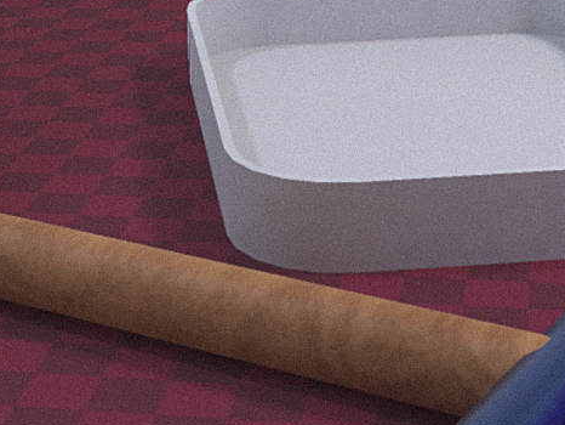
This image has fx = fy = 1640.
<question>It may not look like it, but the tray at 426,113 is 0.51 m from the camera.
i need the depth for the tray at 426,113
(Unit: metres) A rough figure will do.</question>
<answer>0.51</answer>
